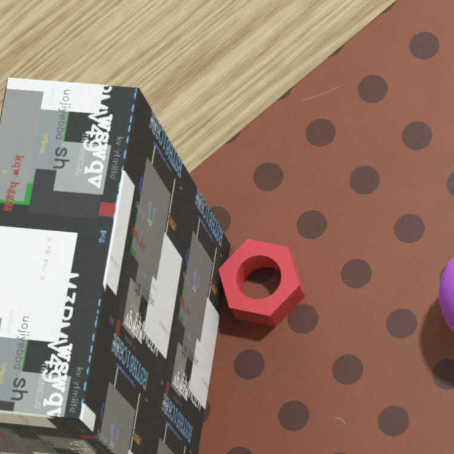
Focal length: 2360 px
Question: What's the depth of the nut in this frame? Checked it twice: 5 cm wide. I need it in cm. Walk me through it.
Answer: True size: about 5.0 cm (given)
Edge pixels: (225, 293), (297, 272)
Apparent size = sqrt((297 - 225)^2 + (293 - 272)^2) = 75 px
Distance from the camera = focal length * true size / apparent size = 2360 * 5.0 / 75 = 157.3 cm
